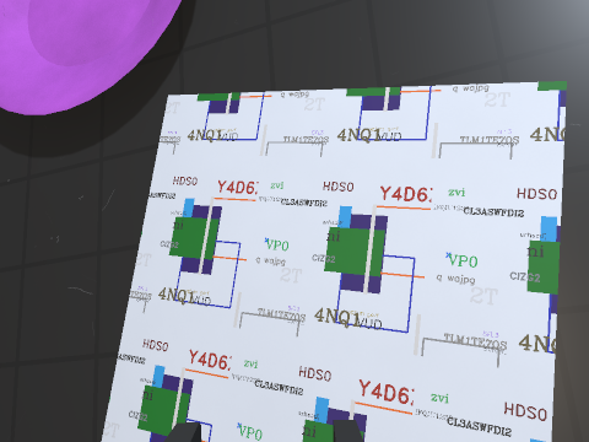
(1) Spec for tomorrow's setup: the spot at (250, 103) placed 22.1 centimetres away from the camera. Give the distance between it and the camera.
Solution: Approximately 27.4 centimetres
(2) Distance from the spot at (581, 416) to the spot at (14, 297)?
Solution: Approximately 30.4 centimetres
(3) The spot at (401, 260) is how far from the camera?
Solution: Approximately 22.5 centimetres
